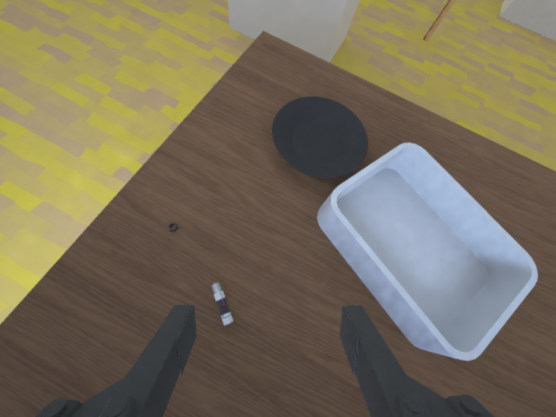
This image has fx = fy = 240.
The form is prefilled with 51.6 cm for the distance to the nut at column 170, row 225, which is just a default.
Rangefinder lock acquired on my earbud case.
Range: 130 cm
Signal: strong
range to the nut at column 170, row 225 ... 29.1 cm
